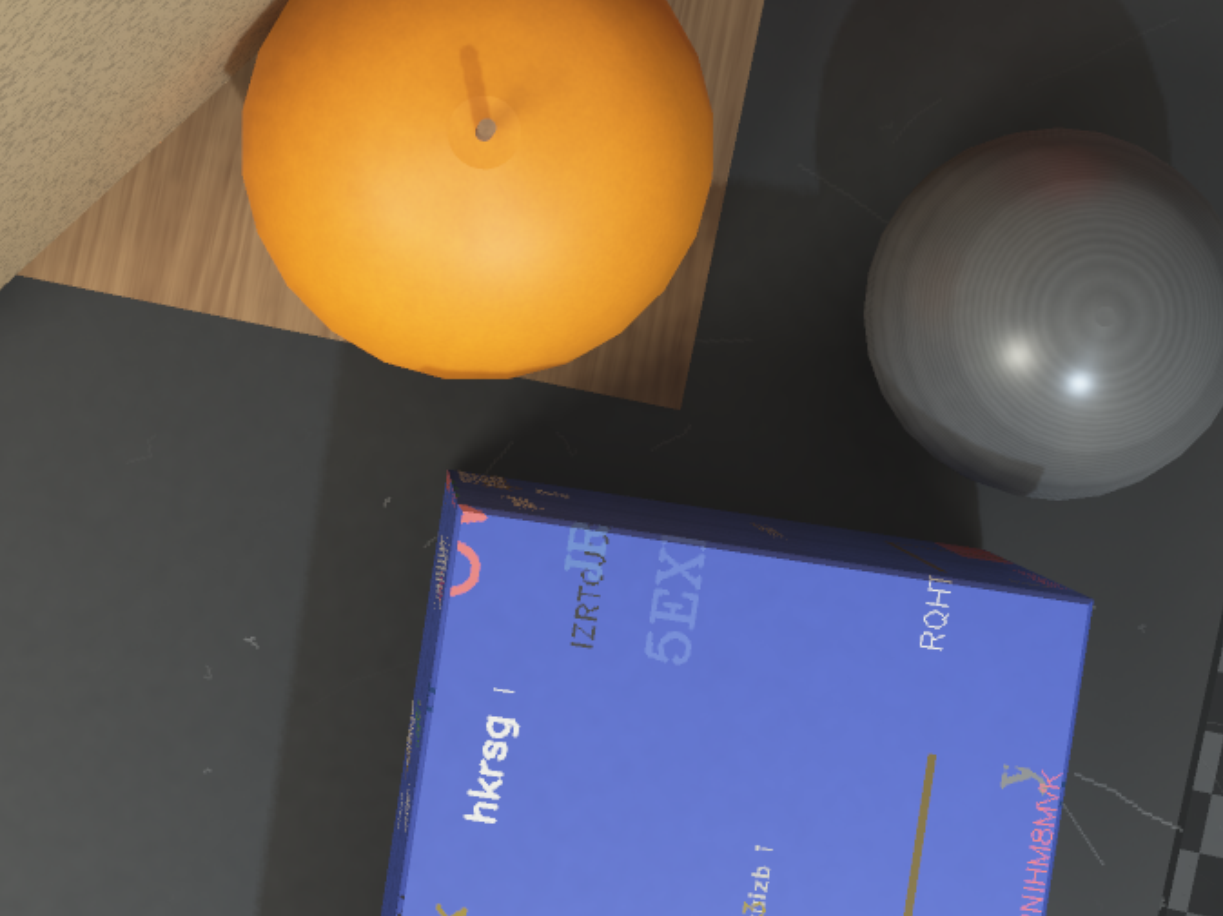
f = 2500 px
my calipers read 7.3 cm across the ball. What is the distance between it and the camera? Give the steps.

Actual size ≈ 7.3 cm (your figure)
Edge pixels: (922, 180), (1187, 446)
Size in the image = √((1187 − 922)² + (446 − 180)²) = 375 px
Depth = focal length × actual size ÷ size in the image = 2500 × 7.3 ÷ 375 = 48.7 cm
